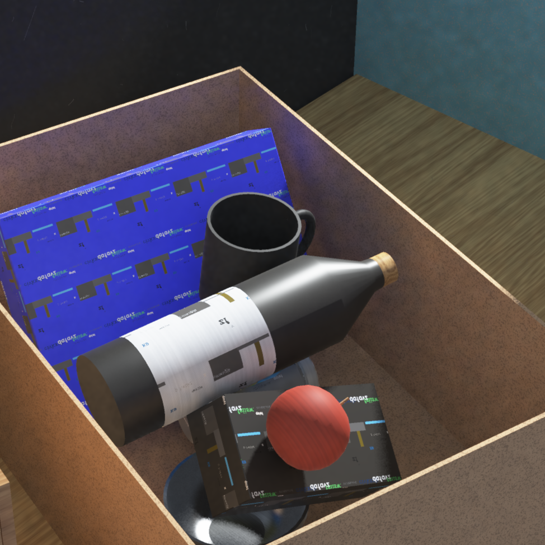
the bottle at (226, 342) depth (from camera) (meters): 1.45
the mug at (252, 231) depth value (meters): 1.63
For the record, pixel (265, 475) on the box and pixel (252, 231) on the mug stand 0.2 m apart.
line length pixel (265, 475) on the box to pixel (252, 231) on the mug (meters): 0.2
